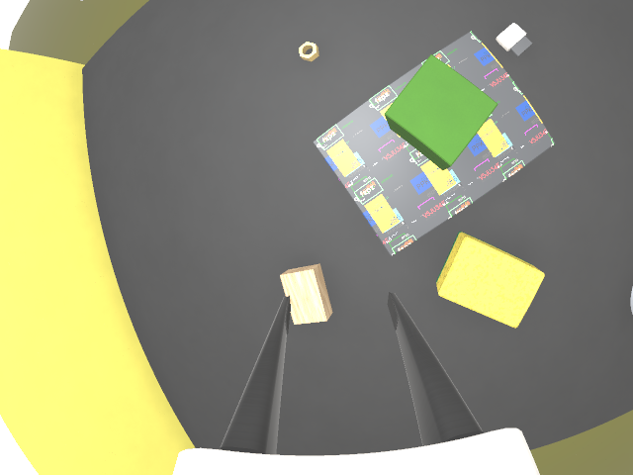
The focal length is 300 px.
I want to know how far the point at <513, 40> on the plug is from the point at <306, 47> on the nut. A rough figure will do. 22 cm.
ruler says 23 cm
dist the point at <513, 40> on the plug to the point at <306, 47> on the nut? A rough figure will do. 23 cm.
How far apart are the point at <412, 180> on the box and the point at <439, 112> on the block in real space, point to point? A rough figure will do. 7 cm.
